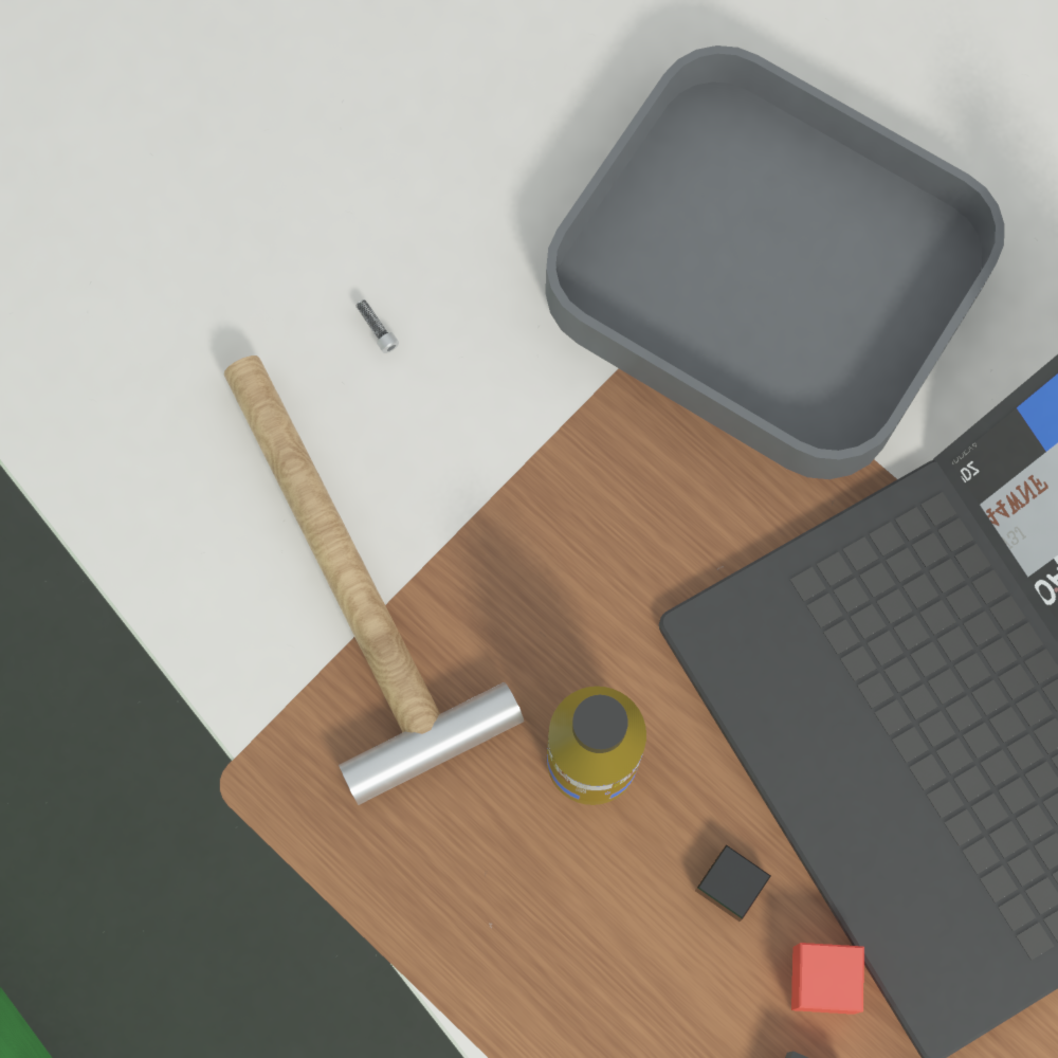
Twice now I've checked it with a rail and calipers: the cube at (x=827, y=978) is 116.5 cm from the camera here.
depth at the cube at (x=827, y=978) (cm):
116.5
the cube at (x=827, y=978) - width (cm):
3.9
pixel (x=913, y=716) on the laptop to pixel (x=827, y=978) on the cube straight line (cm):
16.8
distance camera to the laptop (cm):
123
